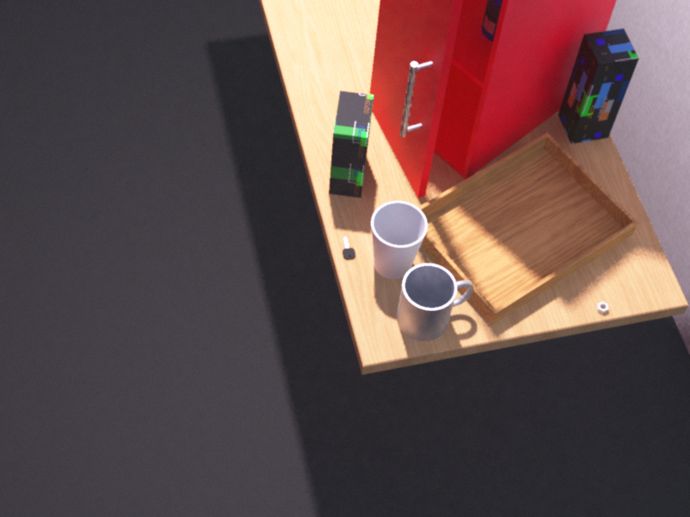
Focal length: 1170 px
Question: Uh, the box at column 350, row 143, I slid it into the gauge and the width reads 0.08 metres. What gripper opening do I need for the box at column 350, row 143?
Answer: 0.08 metres

